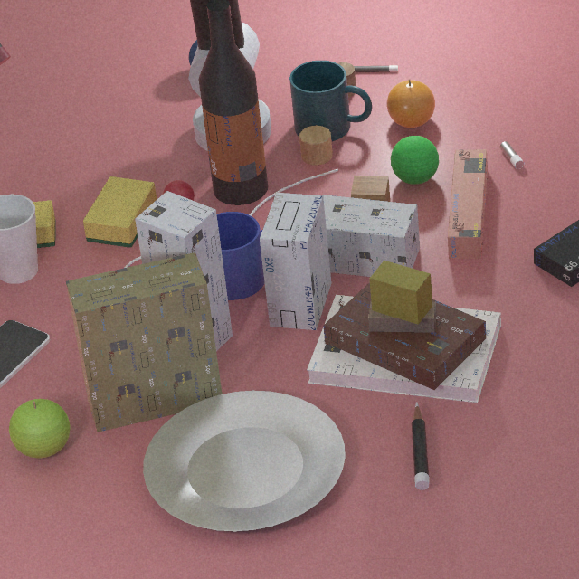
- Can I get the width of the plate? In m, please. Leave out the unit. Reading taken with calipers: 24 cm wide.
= 0.24
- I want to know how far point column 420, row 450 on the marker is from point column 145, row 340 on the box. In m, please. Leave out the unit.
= 0.35
